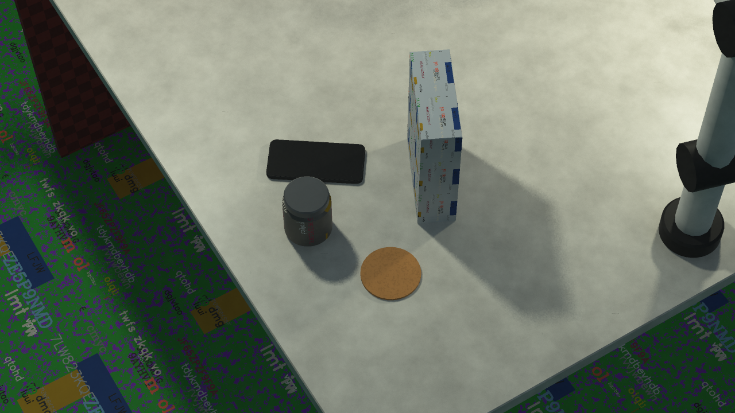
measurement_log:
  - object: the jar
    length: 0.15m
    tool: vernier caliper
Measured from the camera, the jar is 3.21m away.
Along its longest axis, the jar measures 0.15m.
